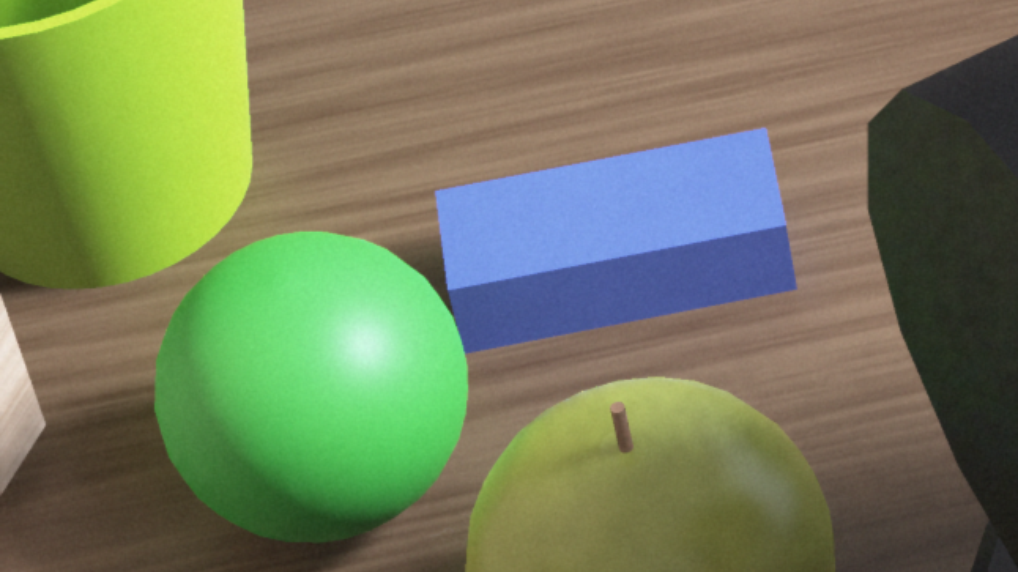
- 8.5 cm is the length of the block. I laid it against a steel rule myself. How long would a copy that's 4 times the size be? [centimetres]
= 34
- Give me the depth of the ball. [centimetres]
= 104.2
